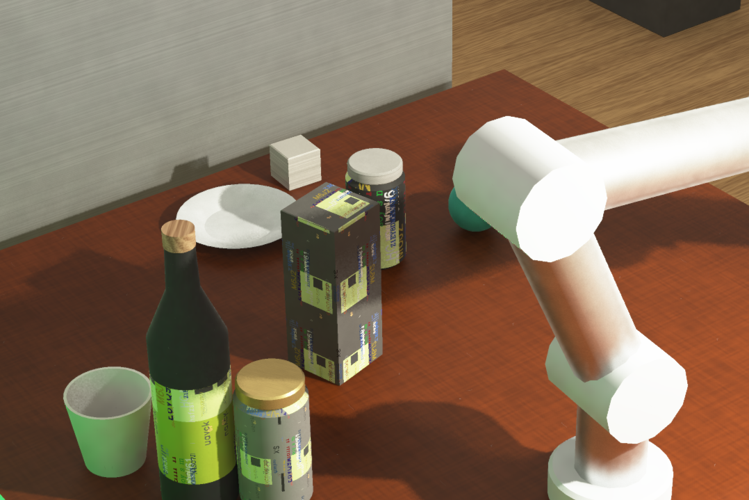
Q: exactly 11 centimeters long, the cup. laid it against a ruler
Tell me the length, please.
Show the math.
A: True size = 11.0 cm (as stated)
So the length is 11.0 cm.
